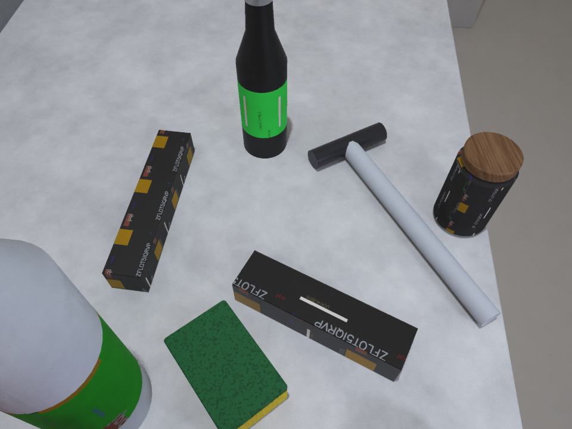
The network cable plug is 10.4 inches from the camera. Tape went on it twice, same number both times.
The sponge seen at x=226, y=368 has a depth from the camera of 17.4 inches.
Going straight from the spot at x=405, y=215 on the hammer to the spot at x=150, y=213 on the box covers 11.8 inches.
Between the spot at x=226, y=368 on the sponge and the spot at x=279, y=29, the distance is 23.2 inches.
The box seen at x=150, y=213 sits 21.4 inches from the camera.
